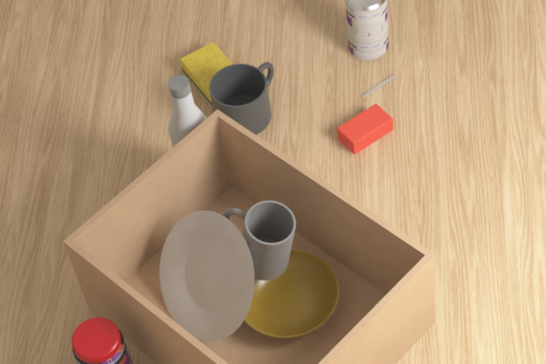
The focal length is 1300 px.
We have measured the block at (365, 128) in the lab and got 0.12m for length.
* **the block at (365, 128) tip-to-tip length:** 0.12m.
